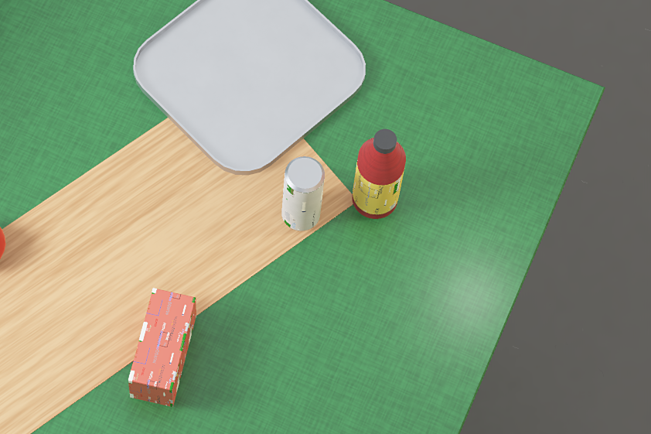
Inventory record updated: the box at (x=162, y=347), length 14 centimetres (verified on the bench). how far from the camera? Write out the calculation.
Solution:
Real size ≈ 14.0 cm (given)
Endpoints: (148, 401), (176, 293)
Apparent size = √((176 − 148)² + (401 − 293)²) = 112 px
Focal length ≈ 1940 px
Depth = focal length × real size ÷ apparent size = 1940 × 14.0 ÷ 112 = 242.5 cm
